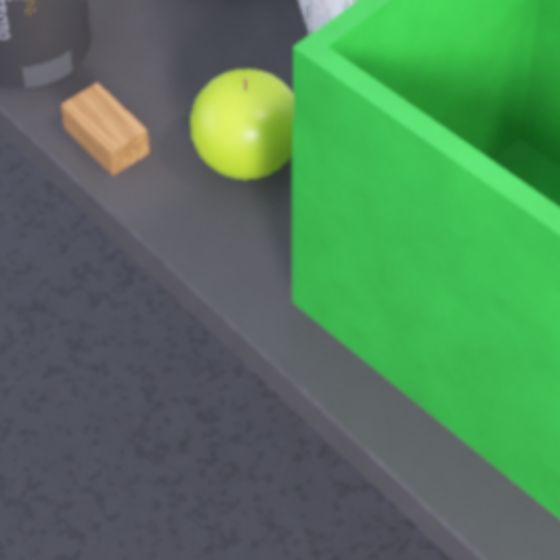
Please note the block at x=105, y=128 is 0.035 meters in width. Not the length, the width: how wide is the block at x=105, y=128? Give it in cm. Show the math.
Real span = 3.5 cm (given)
So the width is 3.5 cm.
